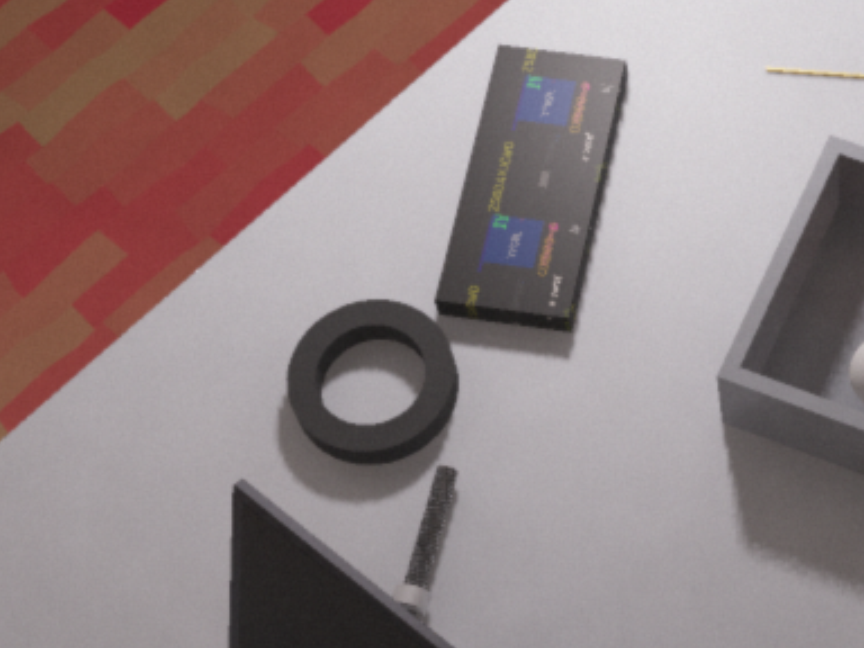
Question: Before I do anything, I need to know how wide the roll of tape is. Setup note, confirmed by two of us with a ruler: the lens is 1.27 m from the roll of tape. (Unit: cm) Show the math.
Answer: Distance from the camera = 127.0 cm, as given
Endpoints: (298, 419), (449, 344)
Size in the image = sqrt((449 - 298)^2 + (419 - 344)^2) = 169 px
Focal length: about 2390 px
Physical size = distance from the camera * size in the image / focal length = 127.0 * 169 / 2390 = 9.0 cm
